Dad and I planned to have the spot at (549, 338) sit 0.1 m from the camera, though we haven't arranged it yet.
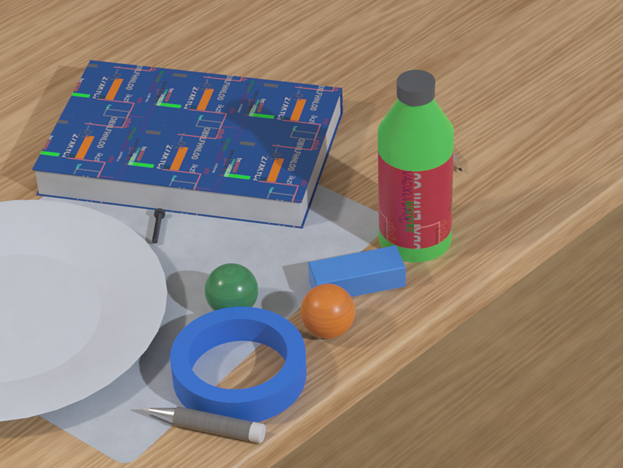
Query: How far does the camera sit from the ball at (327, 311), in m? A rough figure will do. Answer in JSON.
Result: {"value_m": 1.4}
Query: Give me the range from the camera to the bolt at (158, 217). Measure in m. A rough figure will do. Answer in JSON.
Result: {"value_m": 1.6}
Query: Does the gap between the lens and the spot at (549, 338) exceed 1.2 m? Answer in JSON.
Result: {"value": true}
